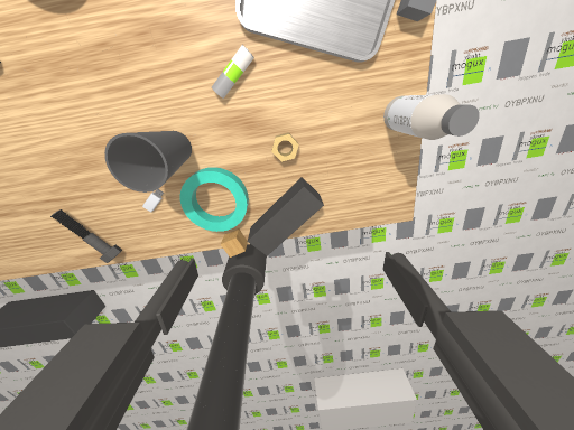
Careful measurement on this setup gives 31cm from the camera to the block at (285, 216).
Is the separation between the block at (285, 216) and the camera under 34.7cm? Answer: yes
